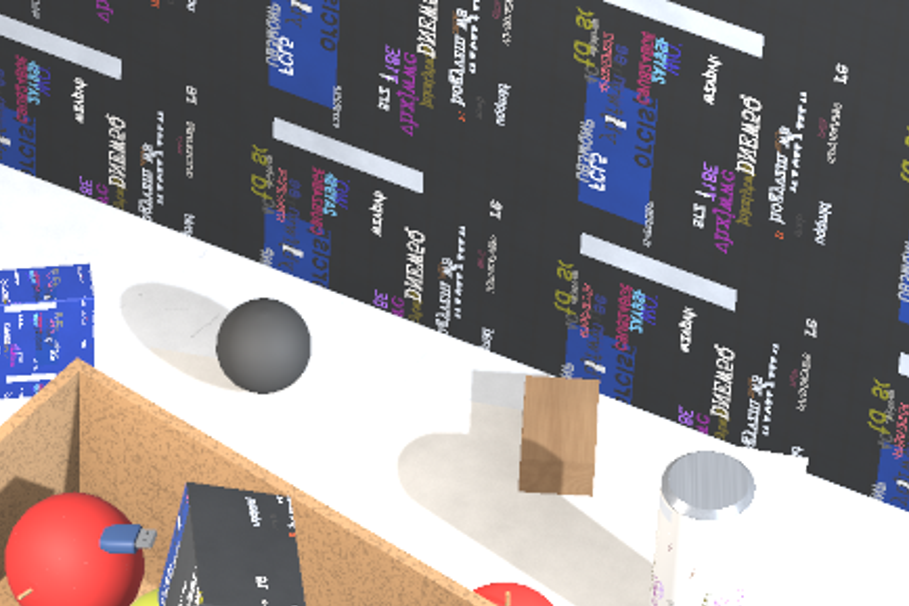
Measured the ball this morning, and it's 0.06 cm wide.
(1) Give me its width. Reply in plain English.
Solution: 0.06 cm can't be right. It looks like about 0.06 m.
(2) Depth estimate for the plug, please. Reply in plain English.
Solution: Roughly 3.7 m.
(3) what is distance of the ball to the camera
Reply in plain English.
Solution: Depth: 3.86 m.
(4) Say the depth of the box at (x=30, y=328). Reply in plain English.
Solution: 3.86 m from the camera.
